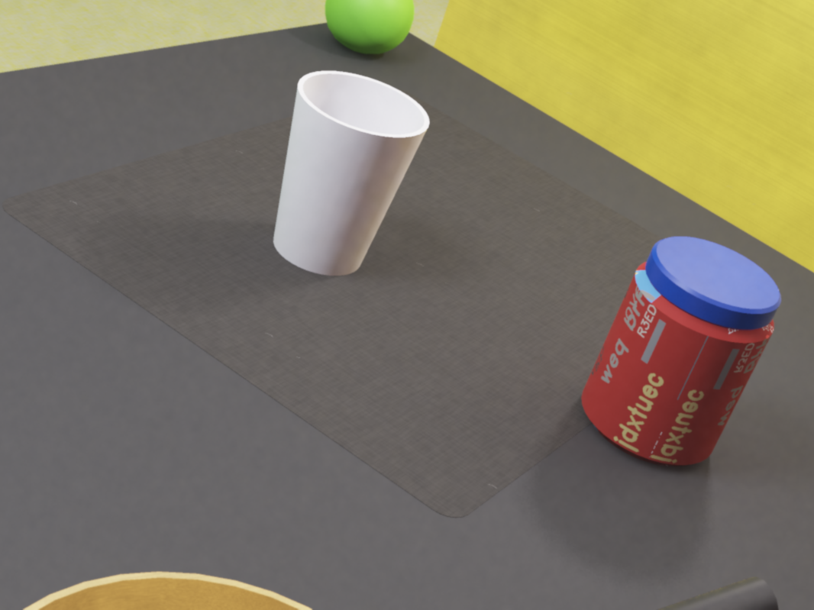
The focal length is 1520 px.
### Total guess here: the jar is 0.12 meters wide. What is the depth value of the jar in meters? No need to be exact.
0.88

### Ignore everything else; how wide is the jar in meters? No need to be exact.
0.09

